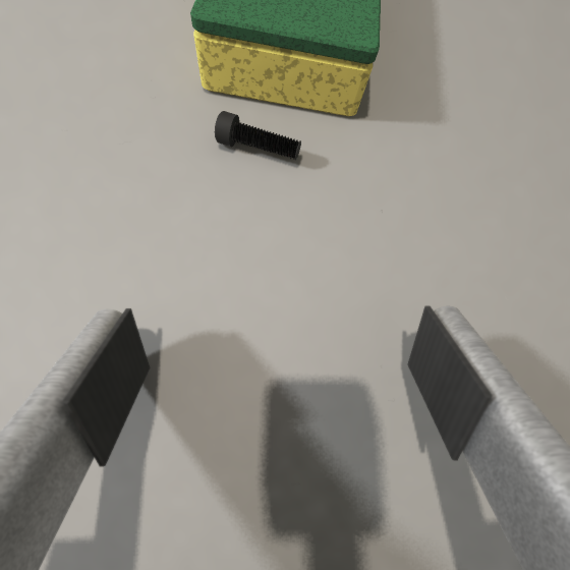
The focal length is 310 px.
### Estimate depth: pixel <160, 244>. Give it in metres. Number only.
0.115

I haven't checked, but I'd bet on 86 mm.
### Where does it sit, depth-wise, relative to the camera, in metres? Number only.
0.115

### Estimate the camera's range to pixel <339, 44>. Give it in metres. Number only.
0.119

